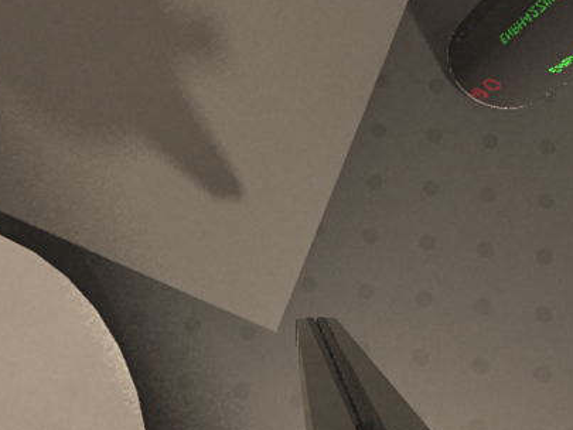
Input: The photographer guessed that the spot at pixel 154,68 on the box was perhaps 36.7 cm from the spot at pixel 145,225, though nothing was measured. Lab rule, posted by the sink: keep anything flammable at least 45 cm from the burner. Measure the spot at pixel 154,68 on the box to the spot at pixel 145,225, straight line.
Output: ~7.1 cm
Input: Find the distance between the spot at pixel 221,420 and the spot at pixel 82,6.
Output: ~20.3 cm
